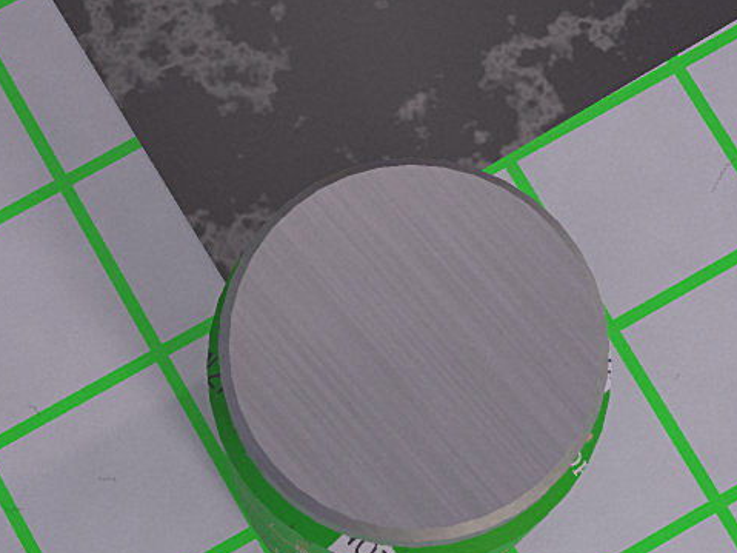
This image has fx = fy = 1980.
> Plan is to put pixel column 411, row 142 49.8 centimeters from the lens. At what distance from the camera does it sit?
50.4 centimeters.
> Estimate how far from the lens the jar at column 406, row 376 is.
35 centimeters.
